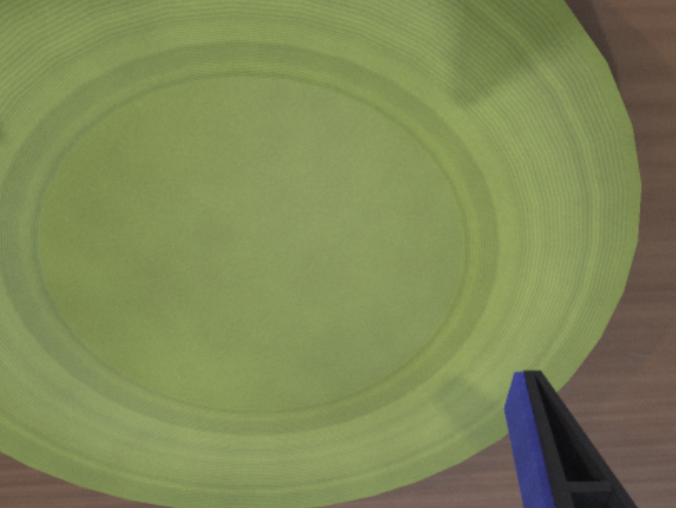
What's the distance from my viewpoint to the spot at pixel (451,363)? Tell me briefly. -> Depth: 19.9 cm.
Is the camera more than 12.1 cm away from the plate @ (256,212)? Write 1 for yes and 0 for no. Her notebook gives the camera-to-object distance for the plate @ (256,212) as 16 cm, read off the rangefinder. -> 1
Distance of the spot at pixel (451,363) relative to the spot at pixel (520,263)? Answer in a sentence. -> I get 4.2 cm.
